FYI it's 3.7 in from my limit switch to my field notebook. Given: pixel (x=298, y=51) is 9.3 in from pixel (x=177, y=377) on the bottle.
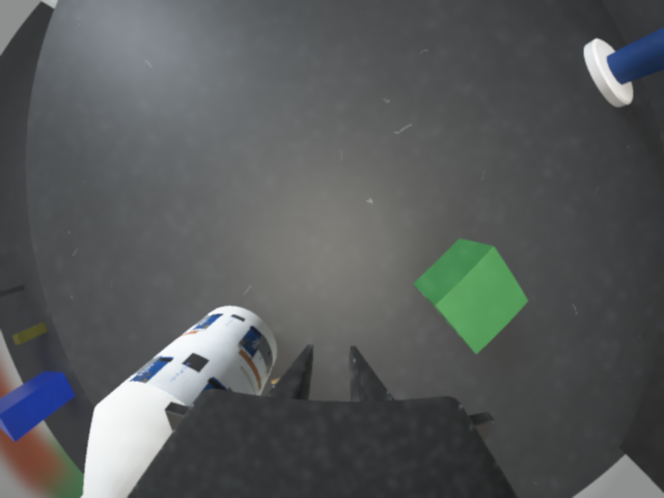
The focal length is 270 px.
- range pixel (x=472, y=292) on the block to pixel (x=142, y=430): 7 in
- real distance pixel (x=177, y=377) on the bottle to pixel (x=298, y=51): 9.3 in
